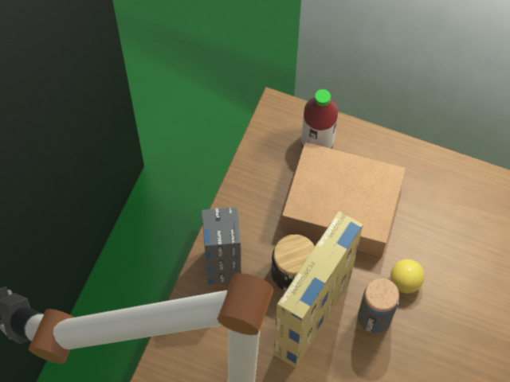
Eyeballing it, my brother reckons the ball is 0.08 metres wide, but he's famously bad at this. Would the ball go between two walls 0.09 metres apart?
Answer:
yes
